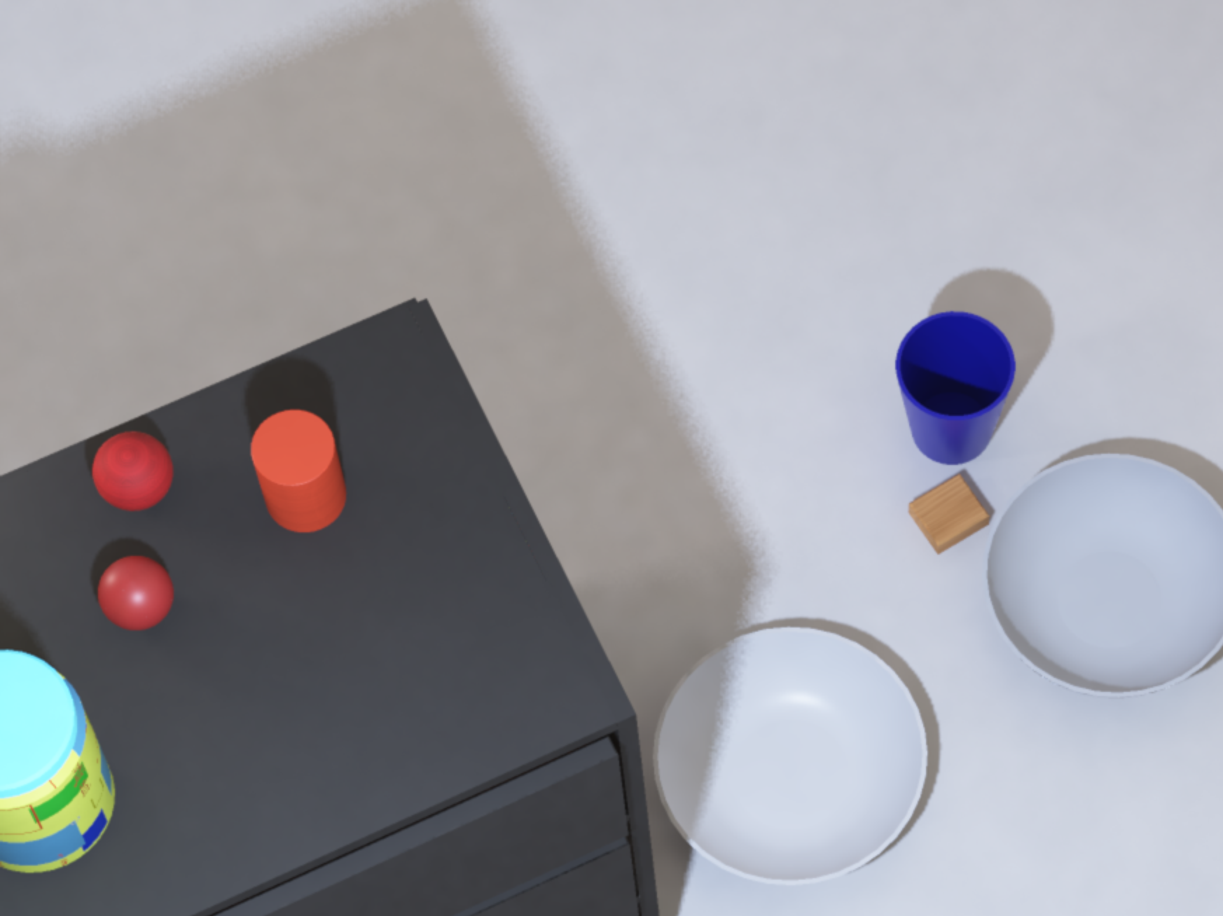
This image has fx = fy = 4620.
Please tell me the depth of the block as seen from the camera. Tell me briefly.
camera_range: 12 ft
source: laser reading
12 ft.
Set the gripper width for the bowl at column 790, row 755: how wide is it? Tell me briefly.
0.7 ft
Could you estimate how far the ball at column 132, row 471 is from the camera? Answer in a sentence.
The depth is 9.9 ft.
